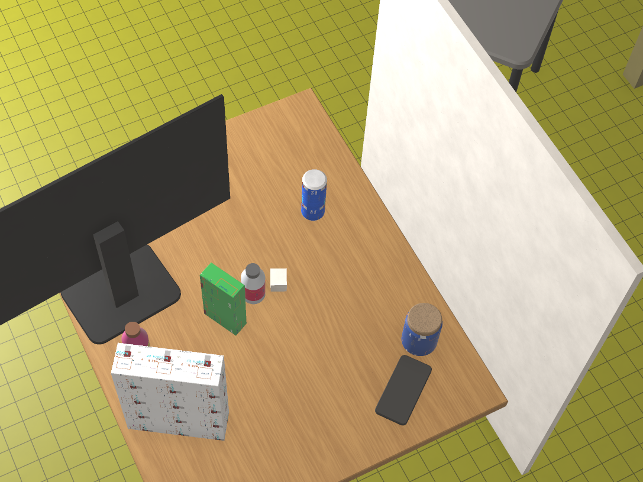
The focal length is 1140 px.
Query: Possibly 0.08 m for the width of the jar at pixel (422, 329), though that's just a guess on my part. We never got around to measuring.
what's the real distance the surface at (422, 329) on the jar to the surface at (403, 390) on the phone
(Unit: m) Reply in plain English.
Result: A string stretched from the surface at (422, 329) on the jar to the surface at (403, 390) on the phone would measure 0.14 m.
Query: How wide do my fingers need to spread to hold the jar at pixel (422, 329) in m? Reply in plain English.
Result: The jar at pixel (422, 329) has a width of 0.07 m.
